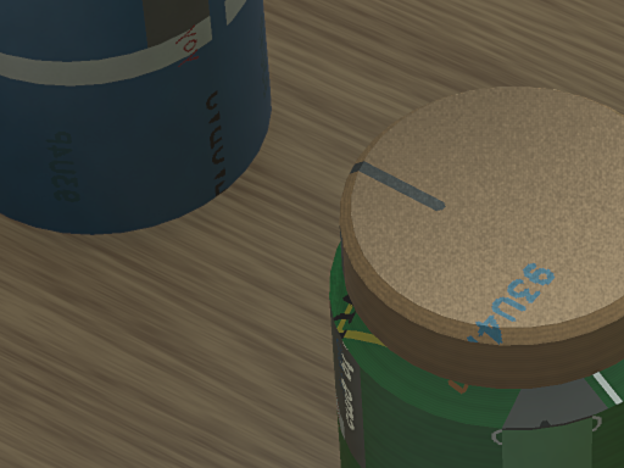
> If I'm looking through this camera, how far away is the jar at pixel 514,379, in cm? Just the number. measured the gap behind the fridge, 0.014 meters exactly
55.1
